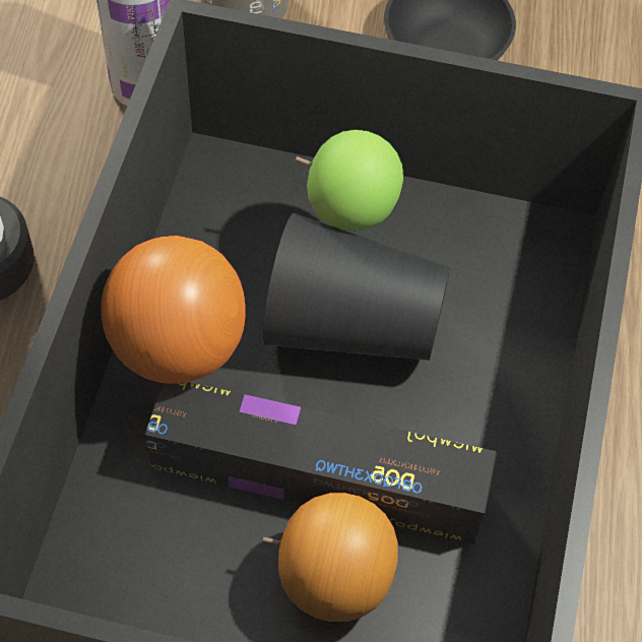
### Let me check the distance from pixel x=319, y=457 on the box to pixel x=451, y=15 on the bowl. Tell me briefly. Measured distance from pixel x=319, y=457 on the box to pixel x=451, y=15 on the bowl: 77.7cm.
77.7cm

